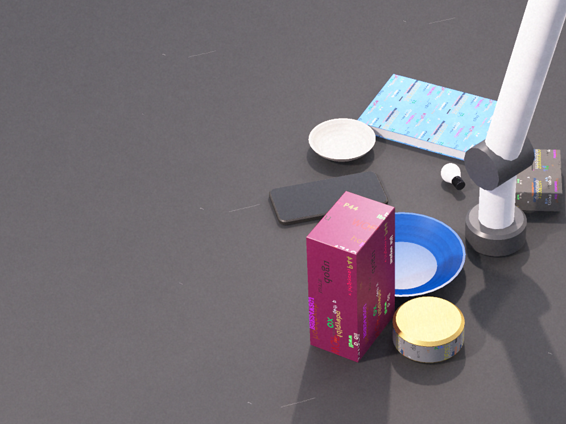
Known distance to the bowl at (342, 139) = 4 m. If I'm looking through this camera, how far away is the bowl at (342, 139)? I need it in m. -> 4
